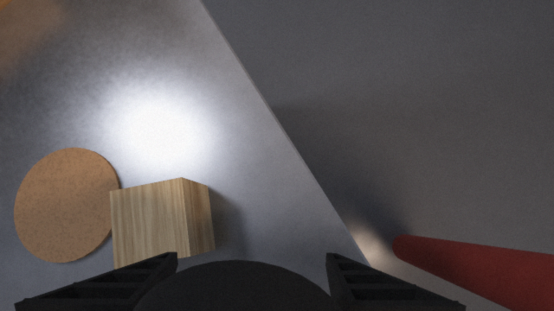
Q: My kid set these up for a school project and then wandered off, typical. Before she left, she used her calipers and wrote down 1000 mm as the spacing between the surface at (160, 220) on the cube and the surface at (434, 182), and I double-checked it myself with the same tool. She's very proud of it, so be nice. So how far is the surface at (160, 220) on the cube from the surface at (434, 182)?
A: 1000 mm
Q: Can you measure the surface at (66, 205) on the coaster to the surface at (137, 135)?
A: I get 72 mm.
